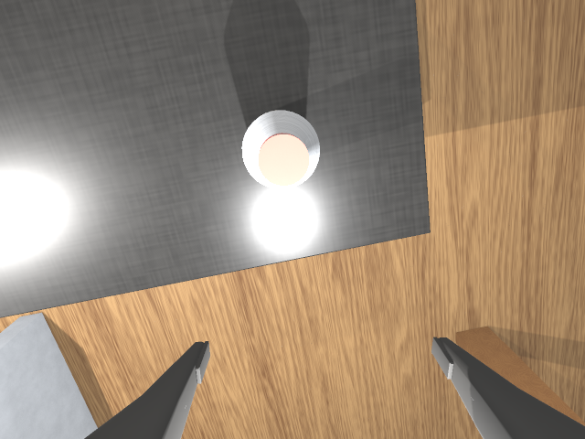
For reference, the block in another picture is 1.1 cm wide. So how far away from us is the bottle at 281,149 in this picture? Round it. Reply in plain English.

Approximately 20 cm.

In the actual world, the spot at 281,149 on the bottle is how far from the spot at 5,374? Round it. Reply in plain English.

I'd say 117 cm.

